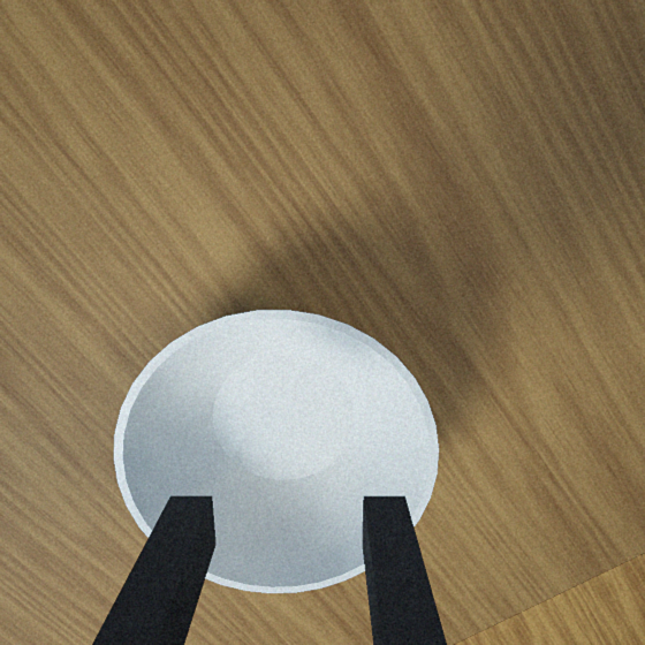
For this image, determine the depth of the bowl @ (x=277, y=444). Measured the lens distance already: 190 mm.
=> That's 190 mm.
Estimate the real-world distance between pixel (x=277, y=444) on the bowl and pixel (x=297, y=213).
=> I get 99 mm.
